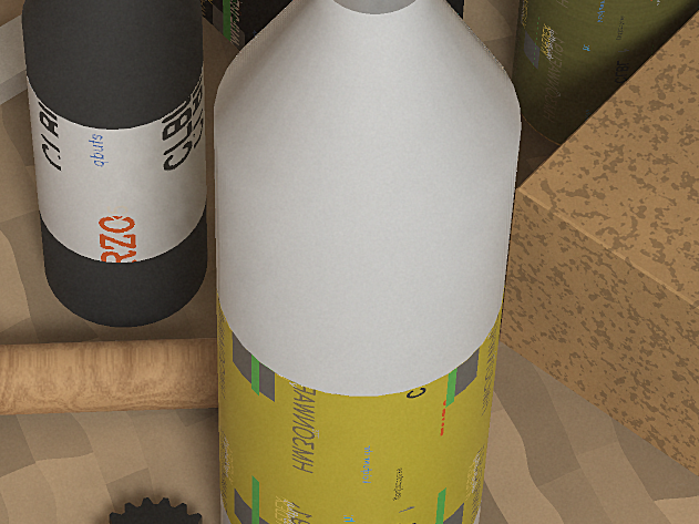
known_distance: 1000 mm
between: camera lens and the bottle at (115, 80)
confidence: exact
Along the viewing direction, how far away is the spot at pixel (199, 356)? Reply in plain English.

1074 mm.

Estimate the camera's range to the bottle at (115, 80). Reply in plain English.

The answer is 1000 mm.

